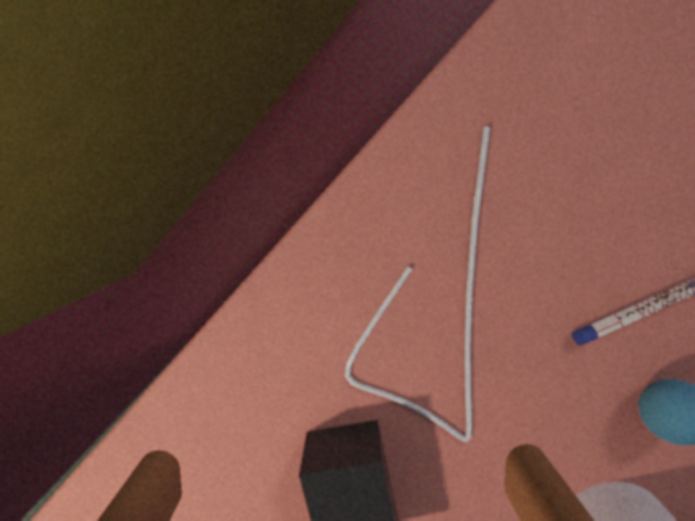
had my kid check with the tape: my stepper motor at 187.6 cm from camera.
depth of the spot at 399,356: 30.3 cm
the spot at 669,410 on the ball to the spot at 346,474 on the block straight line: 21.2 cm
